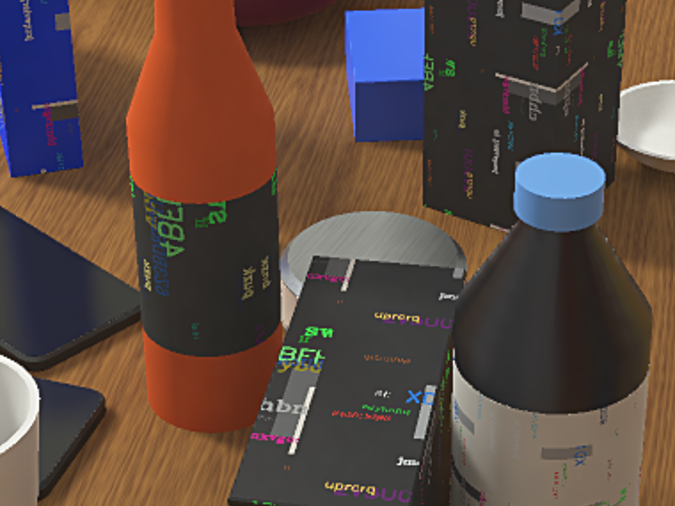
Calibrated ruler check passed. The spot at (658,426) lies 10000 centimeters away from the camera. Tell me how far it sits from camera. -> That 10000 centimeters doesn't fit this picture. I'd estimate 87.3 centimeters.
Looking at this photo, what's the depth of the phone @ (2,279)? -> About 96 centimeters.
